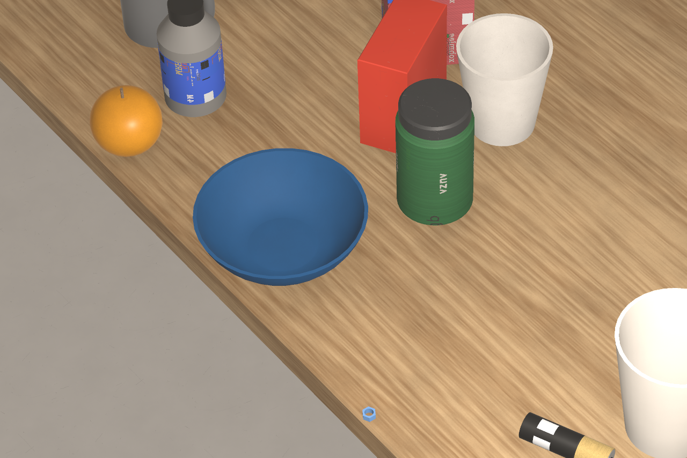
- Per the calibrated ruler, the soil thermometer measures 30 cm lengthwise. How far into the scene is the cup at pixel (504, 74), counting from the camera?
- Its depth is about 193 cm.
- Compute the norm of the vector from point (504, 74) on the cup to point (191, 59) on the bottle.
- It comes to 26 cm.
